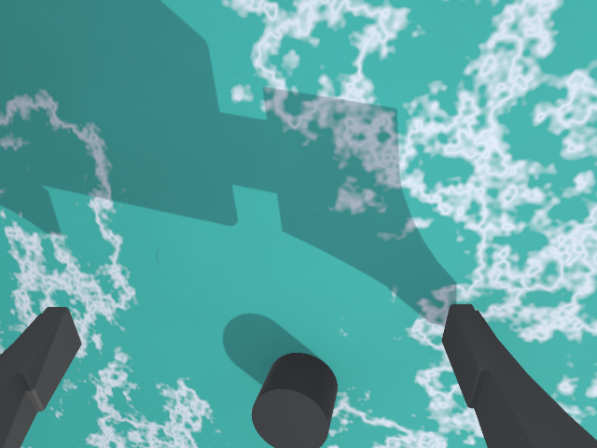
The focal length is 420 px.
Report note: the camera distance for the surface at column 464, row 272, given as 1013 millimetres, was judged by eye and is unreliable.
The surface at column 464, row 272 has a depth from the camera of 114 millimetres.
